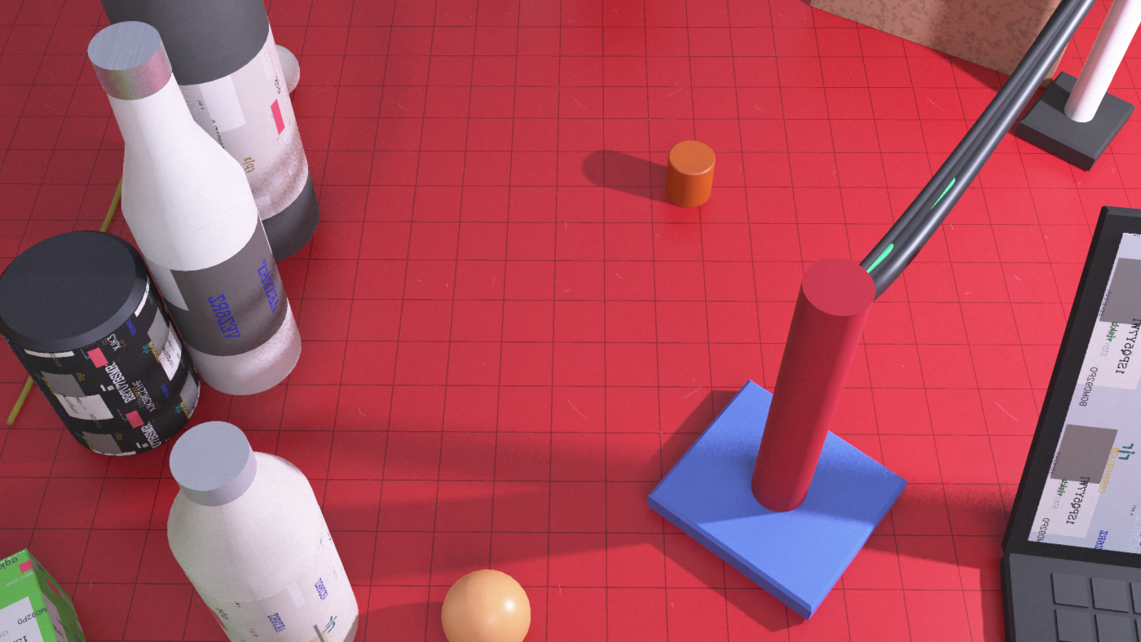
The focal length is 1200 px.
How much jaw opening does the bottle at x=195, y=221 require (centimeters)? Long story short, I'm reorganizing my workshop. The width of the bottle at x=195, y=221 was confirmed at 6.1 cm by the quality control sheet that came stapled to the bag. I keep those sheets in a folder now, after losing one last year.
6.1 cm
